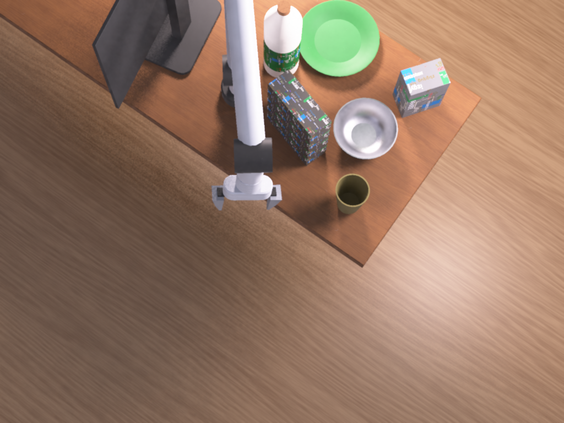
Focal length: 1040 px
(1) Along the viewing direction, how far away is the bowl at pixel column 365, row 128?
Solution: 8.4ft or so.
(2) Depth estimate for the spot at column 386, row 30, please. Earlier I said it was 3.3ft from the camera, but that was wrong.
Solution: Depth: 11.4ft.
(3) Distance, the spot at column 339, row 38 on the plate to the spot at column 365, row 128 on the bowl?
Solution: Straight line: 0.8ft.
